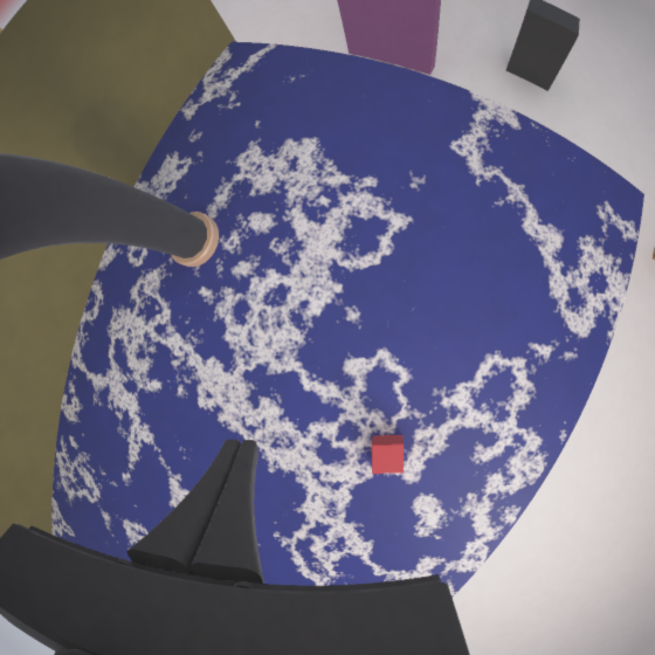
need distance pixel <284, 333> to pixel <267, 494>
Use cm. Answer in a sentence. I'd say 25.8 centimeters.
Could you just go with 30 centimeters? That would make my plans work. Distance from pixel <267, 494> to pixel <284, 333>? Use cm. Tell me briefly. Somewhere around 25.8 centimeters.
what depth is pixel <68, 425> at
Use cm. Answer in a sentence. Pixel <68, 425> sits about 56.5 centimeters away.
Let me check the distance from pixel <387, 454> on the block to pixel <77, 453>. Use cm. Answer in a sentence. My estimate is 68 centimeters.
